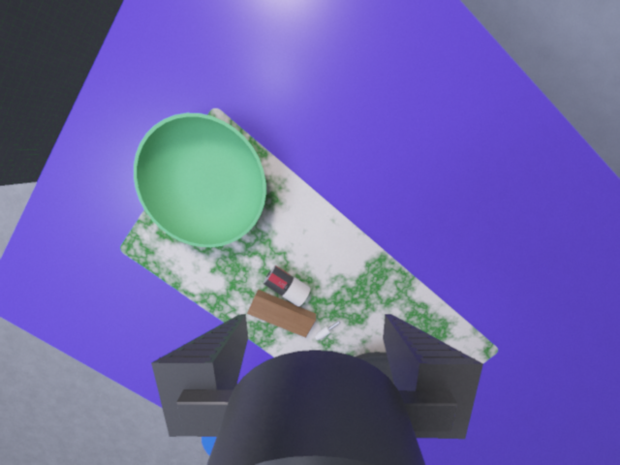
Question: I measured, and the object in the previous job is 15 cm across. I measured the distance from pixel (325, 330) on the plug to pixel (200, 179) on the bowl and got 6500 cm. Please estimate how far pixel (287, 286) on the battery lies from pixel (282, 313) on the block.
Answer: About 4.2 cm.

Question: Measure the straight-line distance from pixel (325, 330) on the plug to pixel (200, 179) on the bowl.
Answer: 6500 cm can't be right. It looks like about 23.5 cm.

